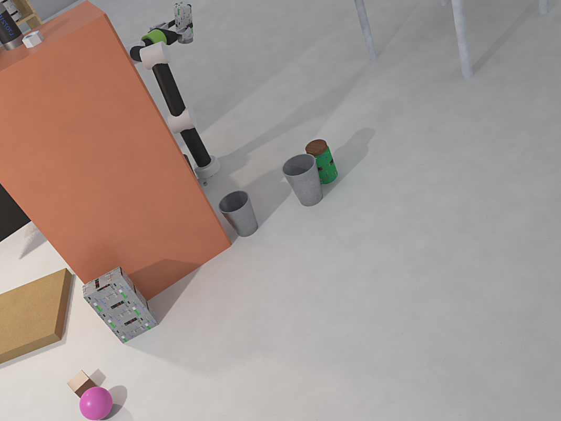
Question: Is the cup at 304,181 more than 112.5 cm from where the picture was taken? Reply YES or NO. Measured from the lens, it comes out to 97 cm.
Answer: NO

